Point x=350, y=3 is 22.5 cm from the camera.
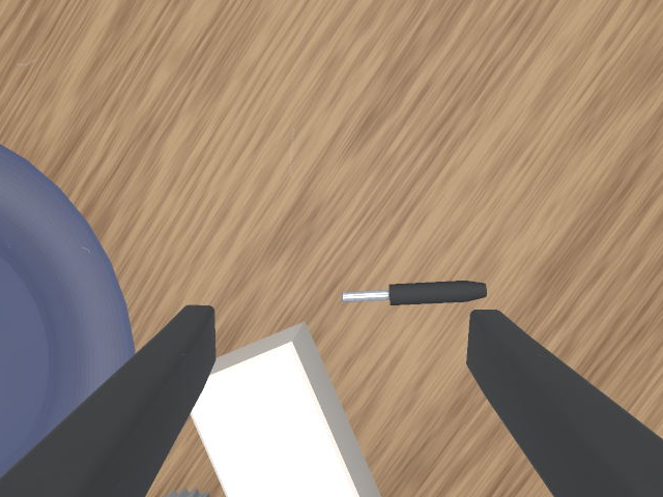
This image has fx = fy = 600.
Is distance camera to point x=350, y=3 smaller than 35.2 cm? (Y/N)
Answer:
Y
